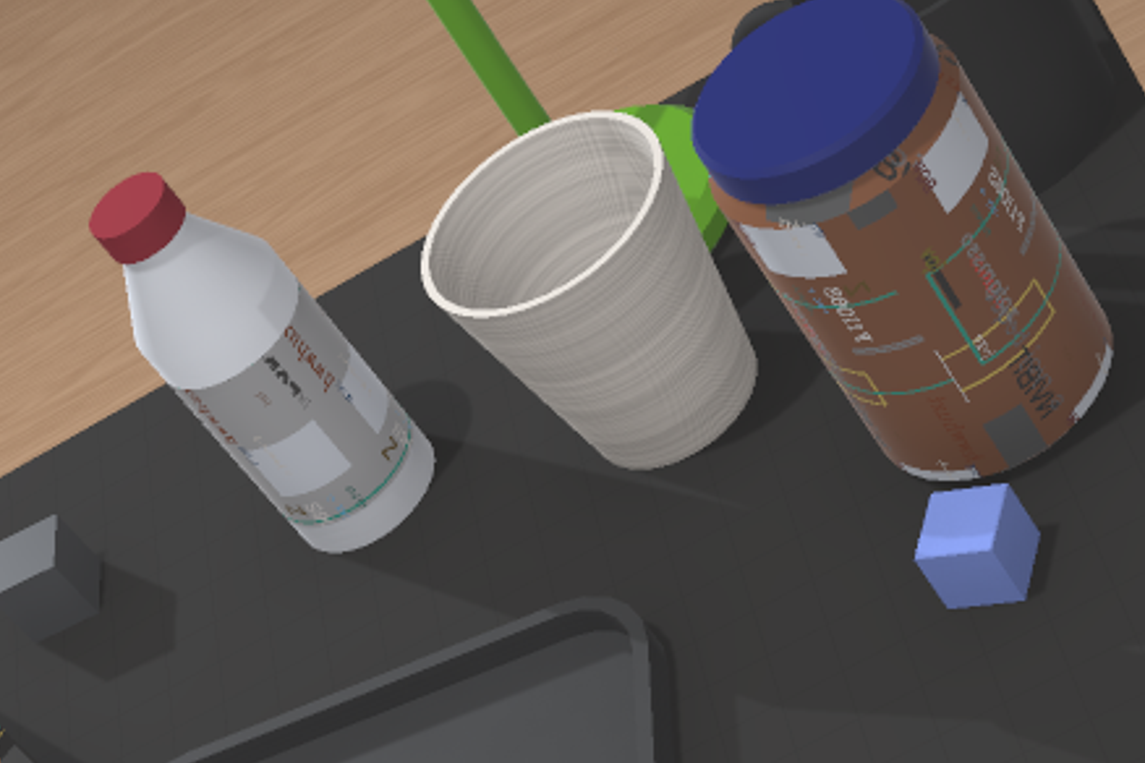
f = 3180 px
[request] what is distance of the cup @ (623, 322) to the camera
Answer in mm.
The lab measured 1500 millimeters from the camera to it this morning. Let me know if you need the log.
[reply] 1500 millimeters
